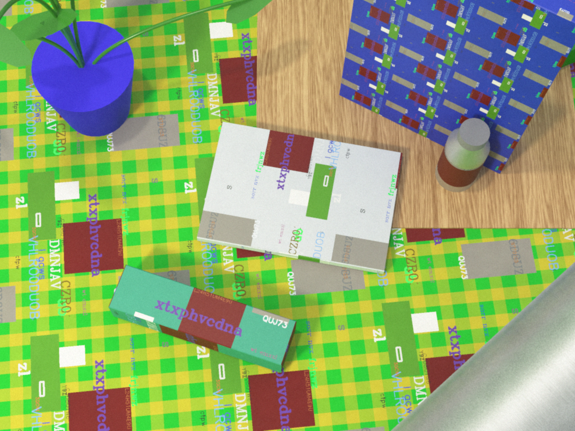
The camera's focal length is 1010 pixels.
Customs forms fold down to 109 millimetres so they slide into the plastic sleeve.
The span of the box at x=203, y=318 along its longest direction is 183 millimetres.
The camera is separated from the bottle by 1007 millimetres.
